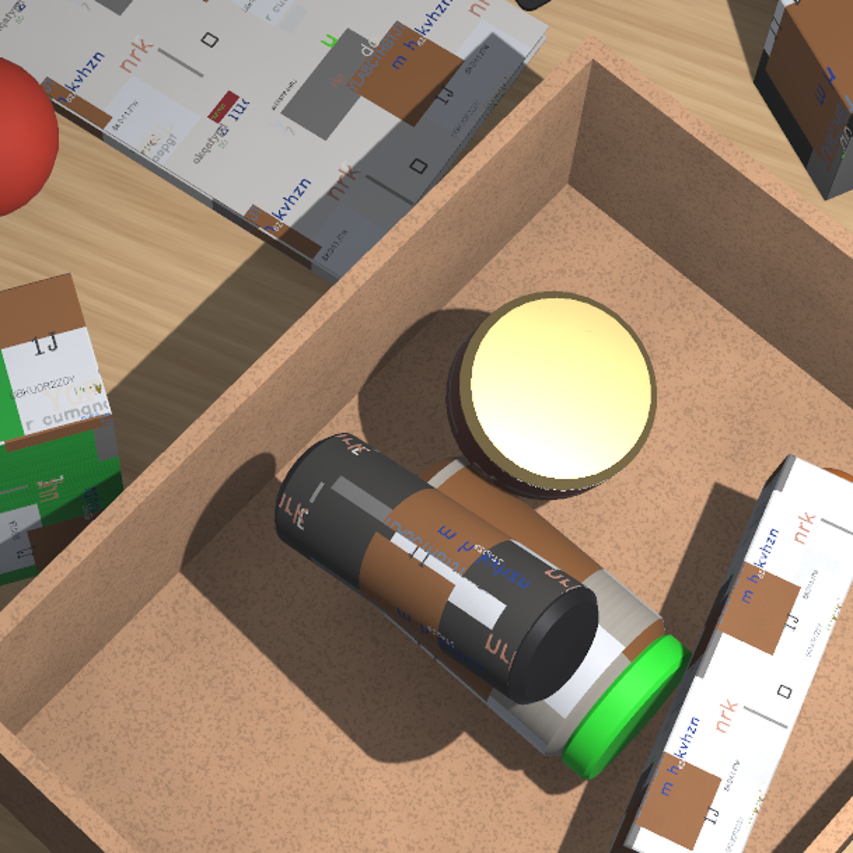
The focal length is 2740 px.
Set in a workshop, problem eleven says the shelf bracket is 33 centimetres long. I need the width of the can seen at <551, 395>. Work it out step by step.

Depth ~ 114.7 cm
Edge pixels: (477, 470), (625, 323)
Span in pixels = sqrt((625 - 477)**2 + (470 - 323)**2) = 209 px
Real span = depth * span in pixels / focal length = 114.7 * 209 / 2740 = 8.7 cm
